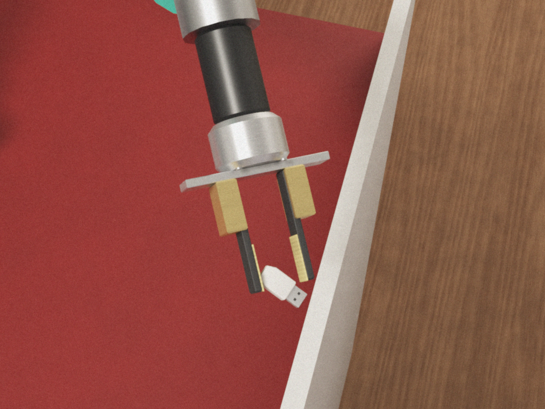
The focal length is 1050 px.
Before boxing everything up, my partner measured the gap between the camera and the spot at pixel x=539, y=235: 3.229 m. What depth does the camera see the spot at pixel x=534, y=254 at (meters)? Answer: 3.184
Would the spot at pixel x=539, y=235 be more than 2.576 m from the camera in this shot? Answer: yes
